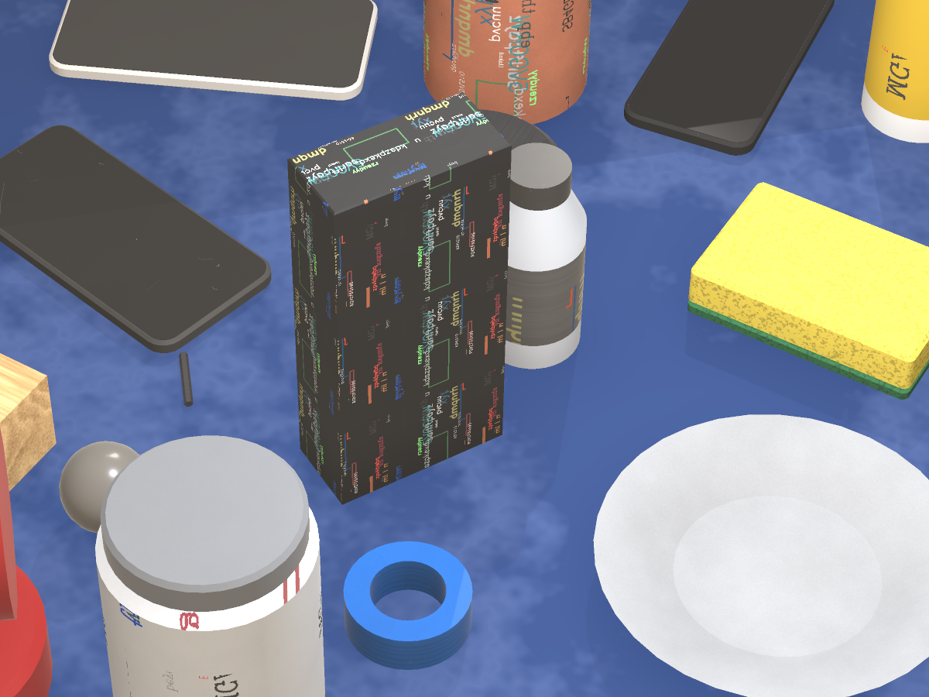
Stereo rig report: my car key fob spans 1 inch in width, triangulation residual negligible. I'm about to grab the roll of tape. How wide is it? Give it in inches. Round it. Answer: roughly 2 inches
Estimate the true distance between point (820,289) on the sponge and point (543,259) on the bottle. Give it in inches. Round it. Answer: Just about 5 inches.
